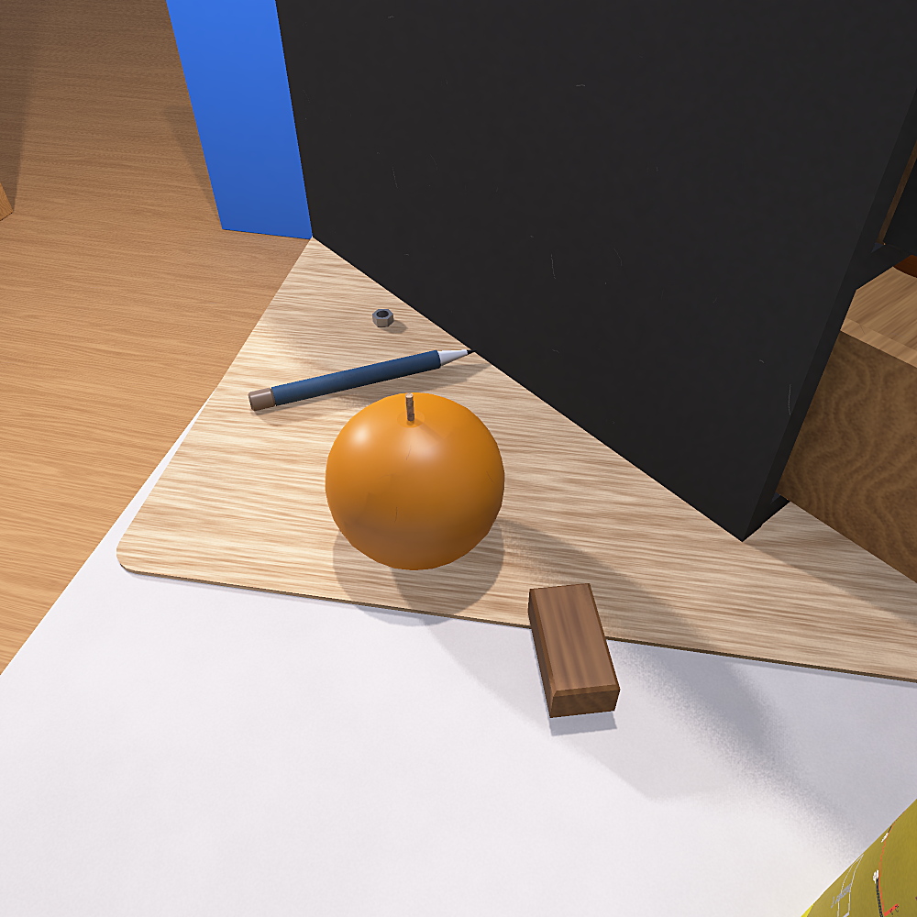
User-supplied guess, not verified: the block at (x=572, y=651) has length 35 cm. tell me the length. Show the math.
Distance ≈ 24.9 cm
Edges: (560, 586), (587, 714)
Apparent size = √((587 - 560)² + (714 - 586)²) = 131 px
Focal length ≈ 760 px
Actual size = distance · apparent size / focal length = 24.9 · 131 / 760 = 4.3 cm
